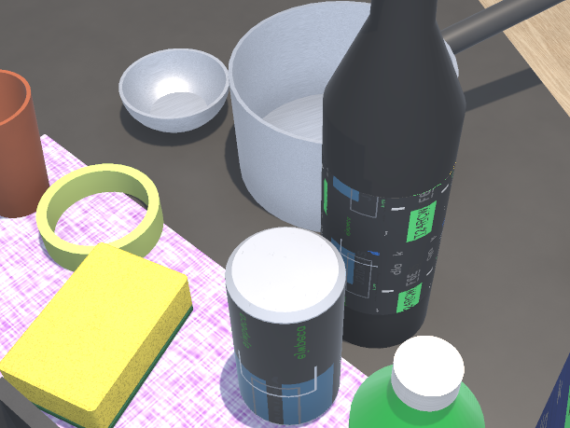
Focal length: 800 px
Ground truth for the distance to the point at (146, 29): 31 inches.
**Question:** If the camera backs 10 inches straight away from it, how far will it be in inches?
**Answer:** 41 inches.

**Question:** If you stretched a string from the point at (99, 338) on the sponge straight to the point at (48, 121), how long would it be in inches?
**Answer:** About 10.6 inches.

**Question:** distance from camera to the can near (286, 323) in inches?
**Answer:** About 16.2 inches.

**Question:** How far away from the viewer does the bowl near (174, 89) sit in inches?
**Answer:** About 28.2 inches.

